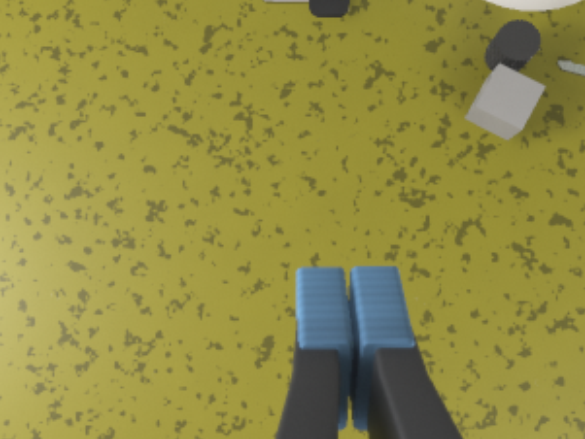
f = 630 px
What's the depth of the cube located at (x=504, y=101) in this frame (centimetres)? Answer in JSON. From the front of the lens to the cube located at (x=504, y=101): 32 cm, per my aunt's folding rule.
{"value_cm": 32}
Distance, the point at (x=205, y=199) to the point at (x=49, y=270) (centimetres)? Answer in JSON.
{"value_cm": 10}
